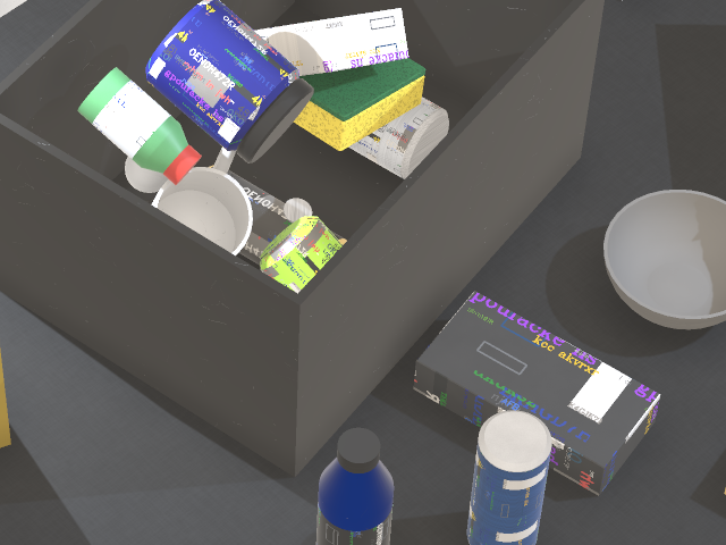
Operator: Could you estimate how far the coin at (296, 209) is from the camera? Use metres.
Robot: 2.23 meters
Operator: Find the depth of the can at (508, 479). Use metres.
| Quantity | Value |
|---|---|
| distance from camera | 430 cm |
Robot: 4.3 meters
